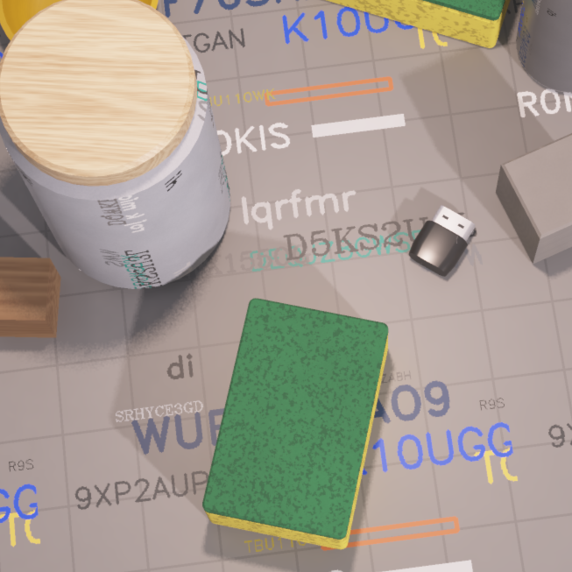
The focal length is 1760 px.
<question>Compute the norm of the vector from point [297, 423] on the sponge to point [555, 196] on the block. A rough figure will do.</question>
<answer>About 16 cm.</answer>
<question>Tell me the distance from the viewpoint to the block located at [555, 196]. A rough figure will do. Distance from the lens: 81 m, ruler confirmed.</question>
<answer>About 81 cm, going by the photo. Is 81 m a typo?</answer>
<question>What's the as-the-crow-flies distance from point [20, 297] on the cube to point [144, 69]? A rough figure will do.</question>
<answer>About 15 cm.</answer>
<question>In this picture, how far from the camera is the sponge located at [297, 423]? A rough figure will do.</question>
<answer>About 79 cm.</answer>
